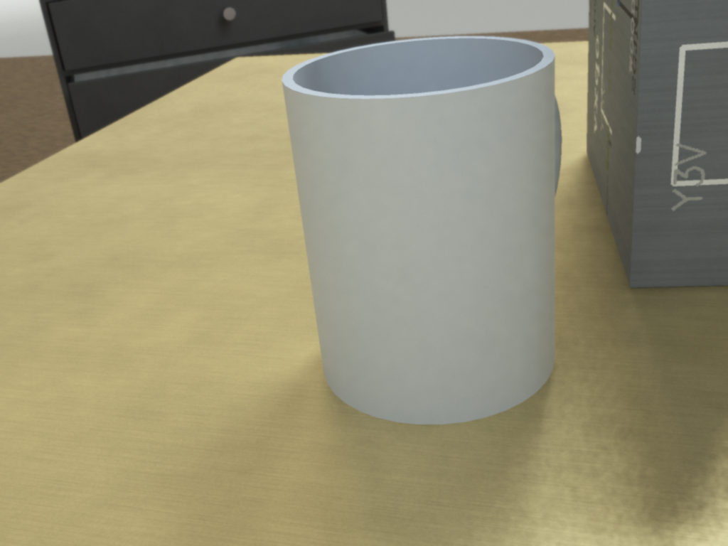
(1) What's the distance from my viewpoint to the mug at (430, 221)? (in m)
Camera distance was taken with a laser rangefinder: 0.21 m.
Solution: 0.21 m
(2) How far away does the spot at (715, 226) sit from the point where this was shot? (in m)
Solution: 0.284 m
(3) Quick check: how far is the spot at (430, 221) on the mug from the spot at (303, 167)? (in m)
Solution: 0.04 m
